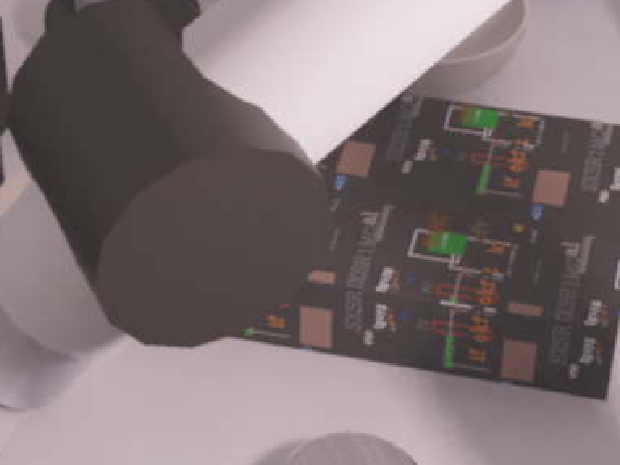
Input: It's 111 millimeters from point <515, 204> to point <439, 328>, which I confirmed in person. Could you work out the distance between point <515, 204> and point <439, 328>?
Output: 111 millimeters
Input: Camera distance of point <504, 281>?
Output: 1361 millimeters
